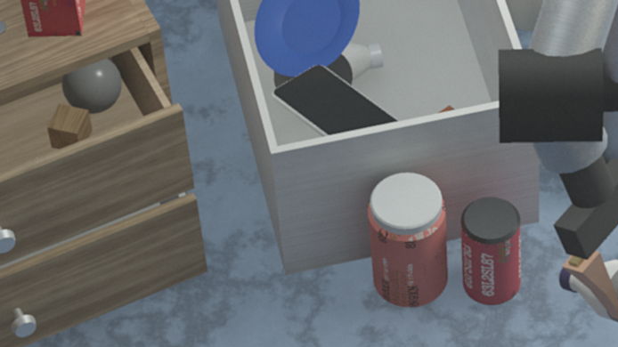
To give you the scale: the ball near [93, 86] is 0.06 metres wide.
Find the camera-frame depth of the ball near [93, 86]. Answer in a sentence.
The depth of the ball near [93, 86] is 2.88 metres.
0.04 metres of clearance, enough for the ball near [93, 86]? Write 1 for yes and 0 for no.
0
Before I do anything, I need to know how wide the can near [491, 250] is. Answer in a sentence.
The can near [491, 250] has a width of 0.06 metres.
